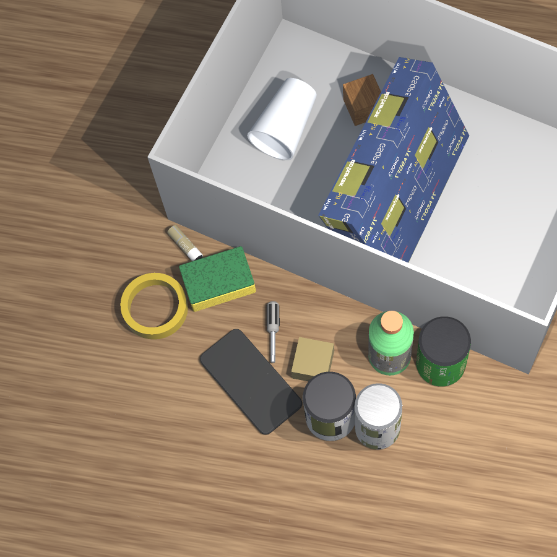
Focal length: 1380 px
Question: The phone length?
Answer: I make the phone about 0.16 m.

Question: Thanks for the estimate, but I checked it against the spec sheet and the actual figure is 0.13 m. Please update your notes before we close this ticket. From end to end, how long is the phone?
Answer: 0.13 m, as you mentioned.

